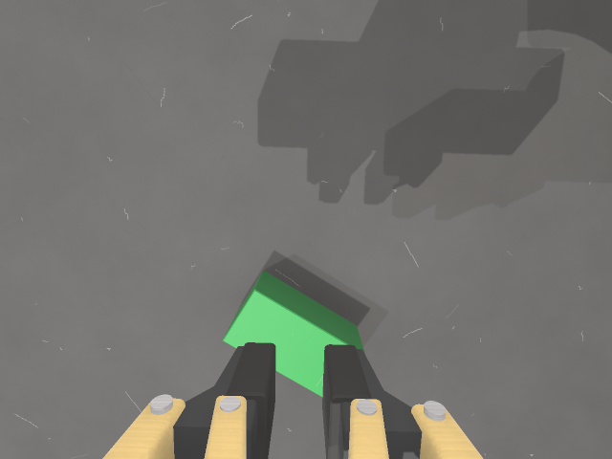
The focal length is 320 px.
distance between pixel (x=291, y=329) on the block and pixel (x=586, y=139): 22.8 cm.
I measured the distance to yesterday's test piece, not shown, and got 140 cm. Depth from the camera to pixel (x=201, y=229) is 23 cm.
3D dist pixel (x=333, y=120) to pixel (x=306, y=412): 22.3 cm.
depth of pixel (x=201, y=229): 23 cm.
